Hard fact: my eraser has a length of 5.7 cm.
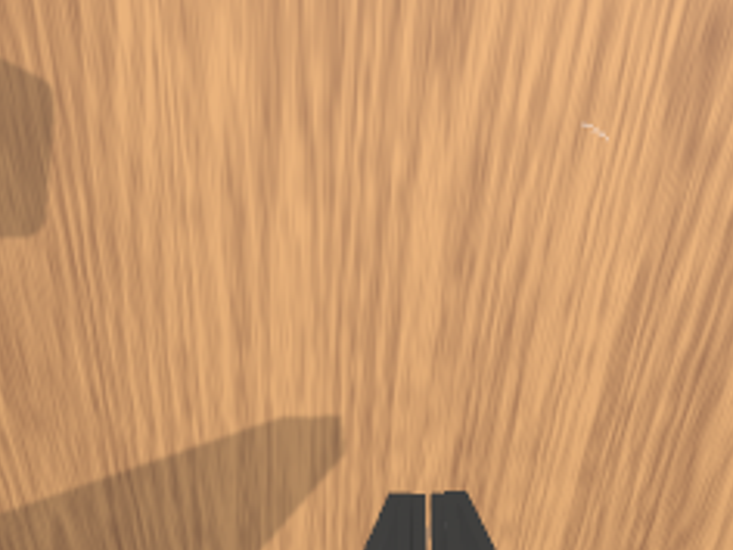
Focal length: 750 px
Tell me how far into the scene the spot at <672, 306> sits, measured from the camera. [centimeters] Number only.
15.2

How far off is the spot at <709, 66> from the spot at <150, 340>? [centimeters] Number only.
12.1

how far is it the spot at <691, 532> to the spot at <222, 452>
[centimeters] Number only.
12.1

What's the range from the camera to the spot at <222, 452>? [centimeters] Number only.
17.5

